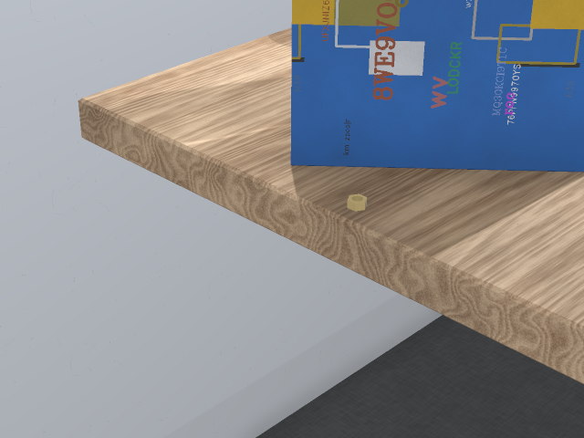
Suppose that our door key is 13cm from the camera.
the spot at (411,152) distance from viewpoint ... 62.4cm
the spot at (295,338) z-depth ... 144.9cm
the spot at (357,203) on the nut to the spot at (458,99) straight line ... 8.5cm
